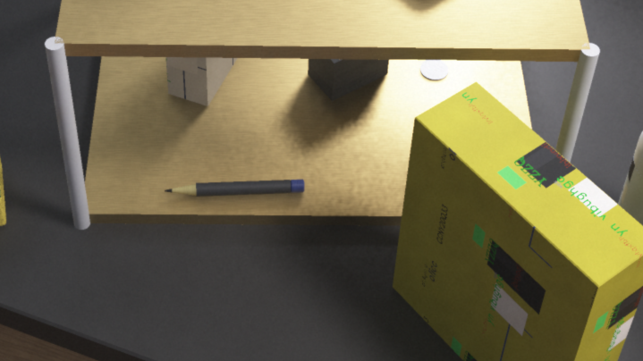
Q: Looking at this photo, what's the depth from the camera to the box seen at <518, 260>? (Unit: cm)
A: about 84.5 centimeters
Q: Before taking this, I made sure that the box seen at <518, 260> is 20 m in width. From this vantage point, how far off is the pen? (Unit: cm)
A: about 104.9 centimeters
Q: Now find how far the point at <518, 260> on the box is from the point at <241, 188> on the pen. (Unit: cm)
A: about 27.7 centimeters
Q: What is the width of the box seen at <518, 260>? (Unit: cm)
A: About 20 centimeters, going by the photo. Is 20 m a typo?
